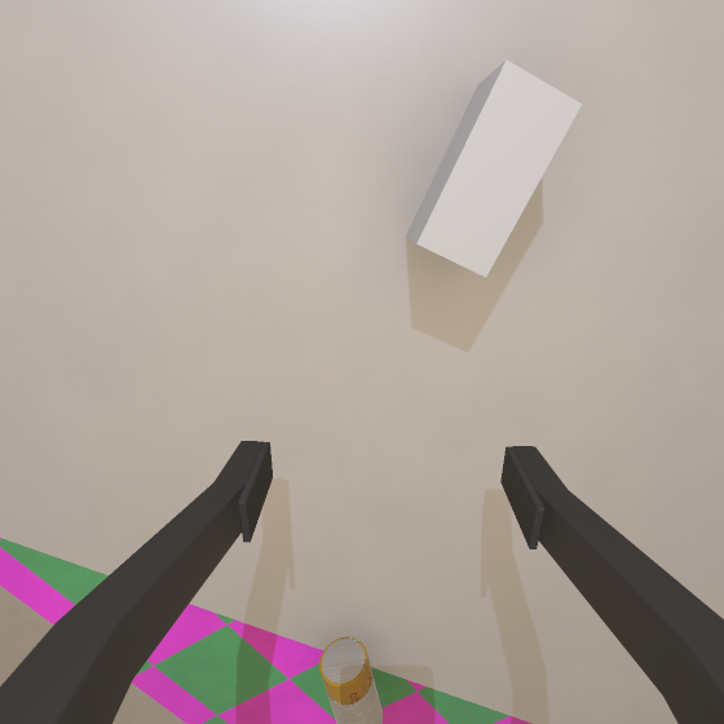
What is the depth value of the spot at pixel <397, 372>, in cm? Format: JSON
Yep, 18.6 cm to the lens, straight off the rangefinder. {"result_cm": 18.6}
